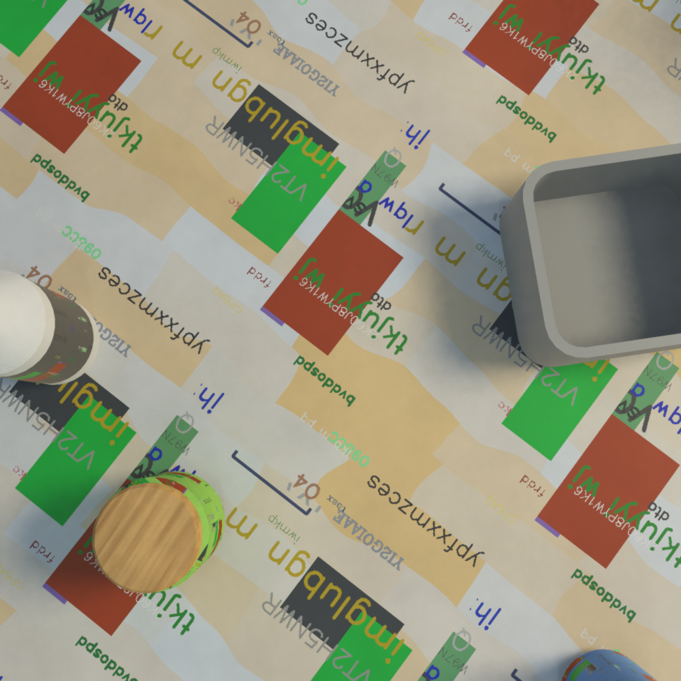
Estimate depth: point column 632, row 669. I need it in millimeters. roughly 552 mm
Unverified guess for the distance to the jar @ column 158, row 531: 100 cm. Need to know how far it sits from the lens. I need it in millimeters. roughly 515 mm
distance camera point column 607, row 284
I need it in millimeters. roughly 632 mm
